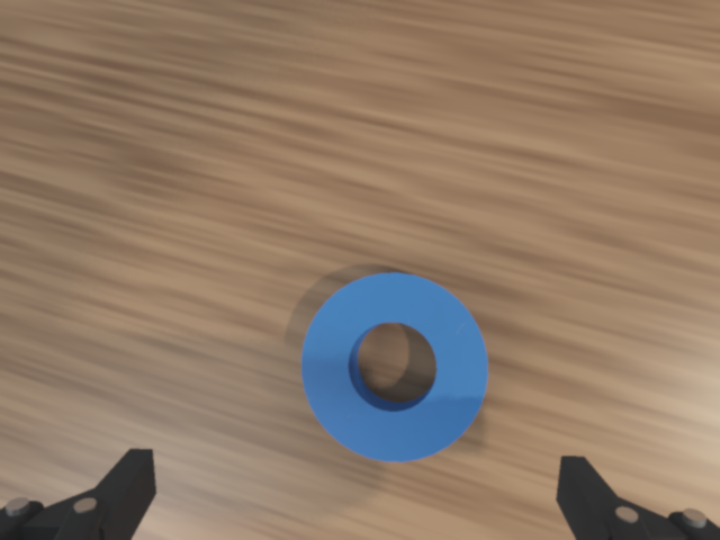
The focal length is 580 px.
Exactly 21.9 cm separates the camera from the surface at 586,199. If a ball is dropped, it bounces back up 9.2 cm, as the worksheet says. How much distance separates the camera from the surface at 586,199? 21.9 cm
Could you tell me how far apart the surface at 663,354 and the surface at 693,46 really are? around 11.4 cm
